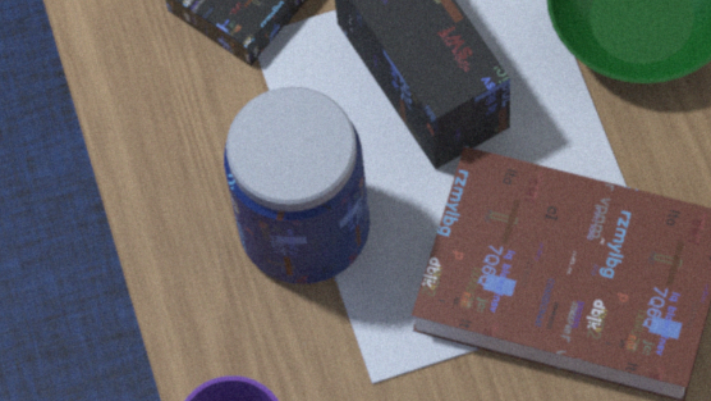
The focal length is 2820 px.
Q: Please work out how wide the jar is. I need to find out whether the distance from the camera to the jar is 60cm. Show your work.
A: Depth ≈ 179.4 cm
Opposite edges: (230, 194), (364, 175)
Size in pixels = sqrt((364 - 230)^2 + (194 - 175)^2) = 135 px
Physical size = depth * size in pixels / focal length = 179.4 * 135 / 2820 = 8.6 cm
